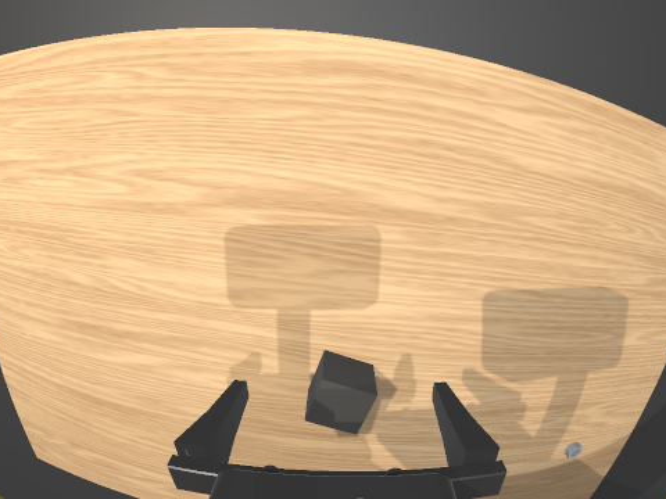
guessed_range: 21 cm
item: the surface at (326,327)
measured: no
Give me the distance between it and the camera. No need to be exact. That's 20 cm.
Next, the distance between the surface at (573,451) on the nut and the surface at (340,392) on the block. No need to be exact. I'd say 21 cm.
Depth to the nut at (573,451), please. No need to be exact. Depth: 22 cm.
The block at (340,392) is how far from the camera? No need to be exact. Depth: 18 cm.
